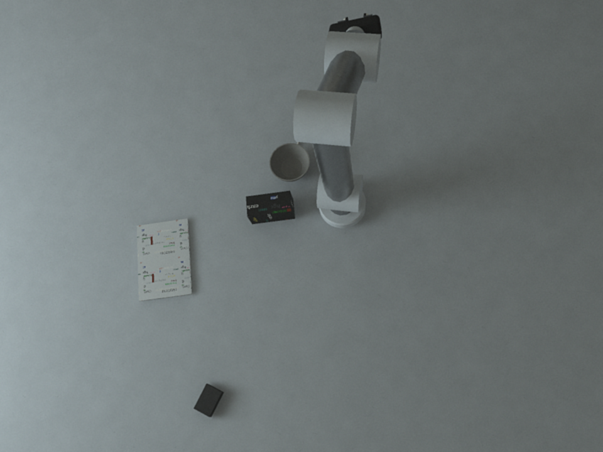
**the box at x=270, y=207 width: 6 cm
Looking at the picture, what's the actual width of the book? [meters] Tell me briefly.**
0.12 m wide.

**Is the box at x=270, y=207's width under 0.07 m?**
Yes

